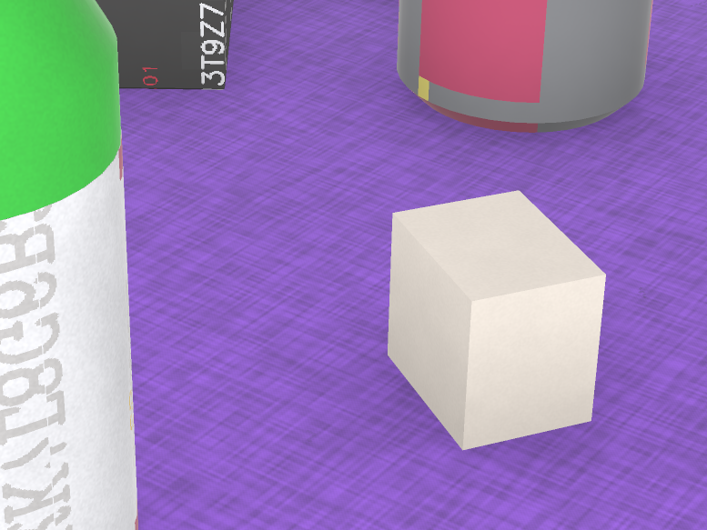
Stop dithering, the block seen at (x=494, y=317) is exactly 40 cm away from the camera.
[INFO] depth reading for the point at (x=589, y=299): 40.8 cm
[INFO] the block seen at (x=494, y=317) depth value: 40 cm
